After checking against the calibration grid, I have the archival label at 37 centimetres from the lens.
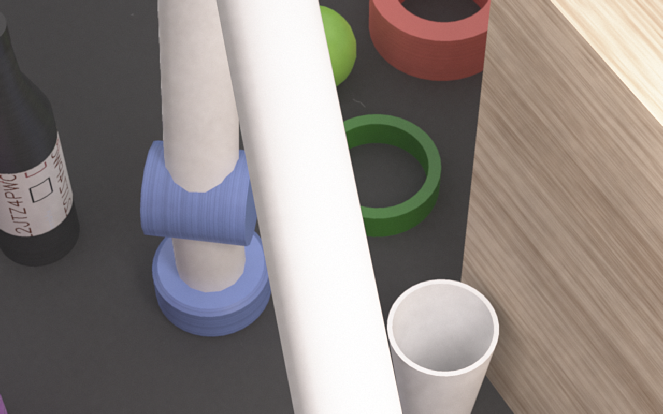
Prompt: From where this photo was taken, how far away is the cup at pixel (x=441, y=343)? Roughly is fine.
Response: roughly 114 centimetres

